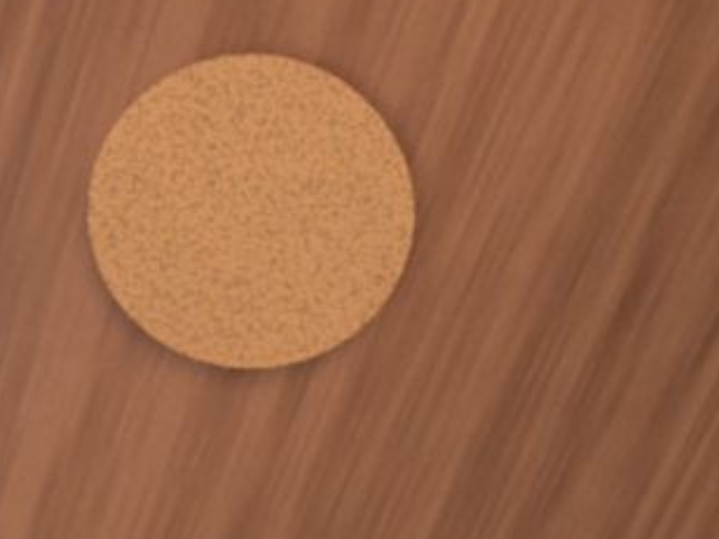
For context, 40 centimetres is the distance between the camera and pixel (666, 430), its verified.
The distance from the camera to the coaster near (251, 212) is 35.9 centimetres.
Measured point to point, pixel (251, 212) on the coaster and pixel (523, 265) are 9 centimetres apart.
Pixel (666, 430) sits 40 centimetres from the camera.
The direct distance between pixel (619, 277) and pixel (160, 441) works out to 16.3 centimetres.
